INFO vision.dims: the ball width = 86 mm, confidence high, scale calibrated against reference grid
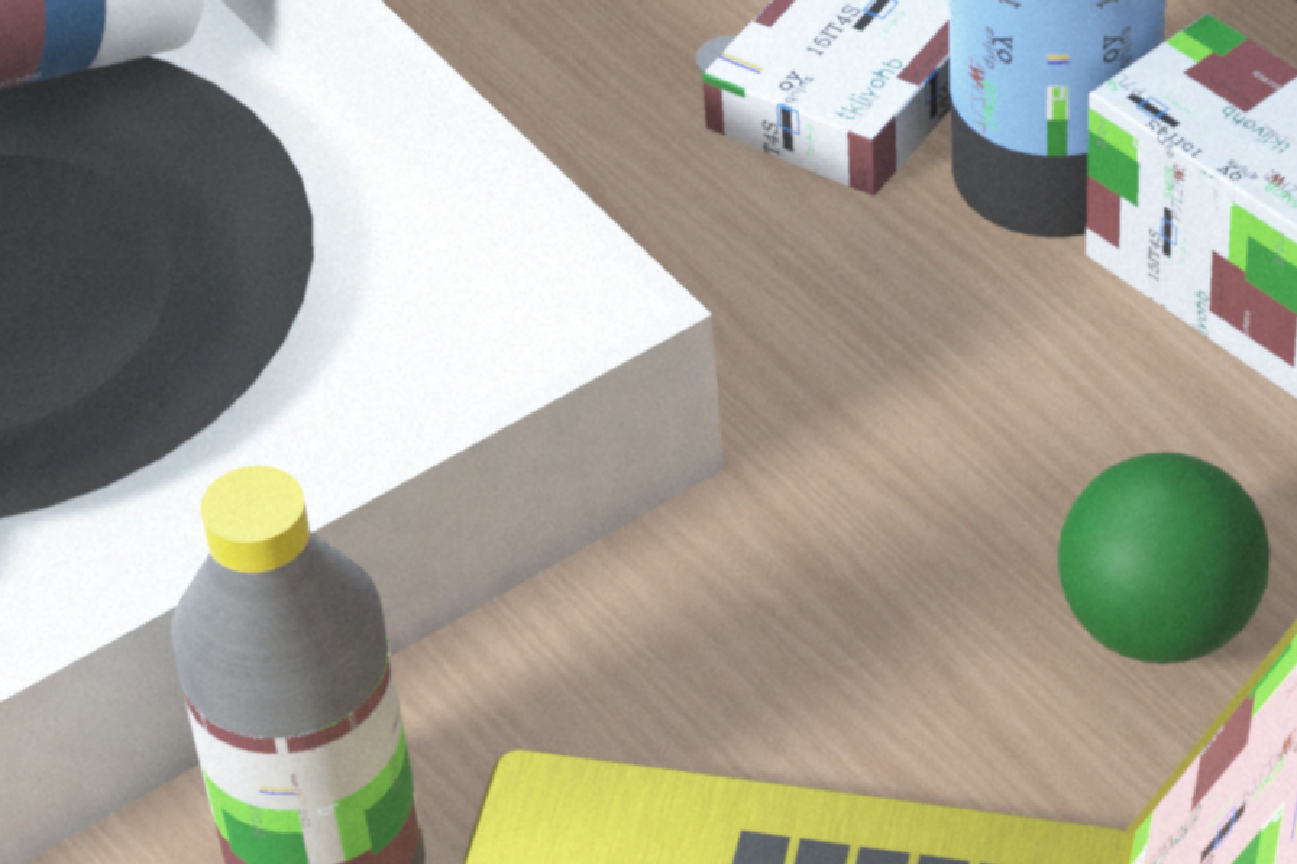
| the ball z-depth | 1638 mm |
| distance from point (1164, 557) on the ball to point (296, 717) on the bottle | 360 mm |
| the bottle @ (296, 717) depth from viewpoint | 1517 mm |
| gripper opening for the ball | 86 mm |
